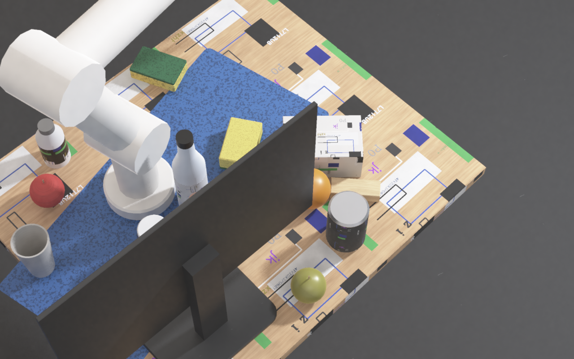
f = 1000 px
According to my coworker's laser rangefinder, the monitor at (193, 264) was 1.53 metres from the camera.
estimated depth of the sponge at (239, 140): 1.93 metres
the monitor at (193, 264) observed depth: 1.53 metres
